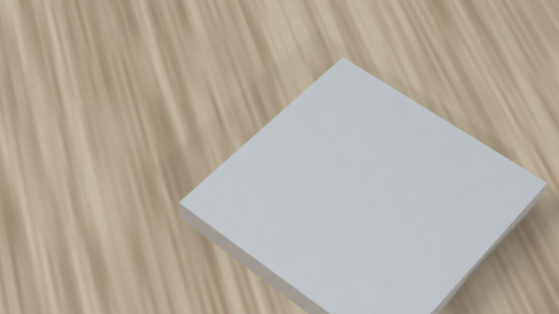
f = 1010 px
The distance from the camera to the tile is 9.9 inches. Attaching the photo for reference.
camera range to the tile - 9.9 inches.
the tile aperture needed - 2.6 inches.
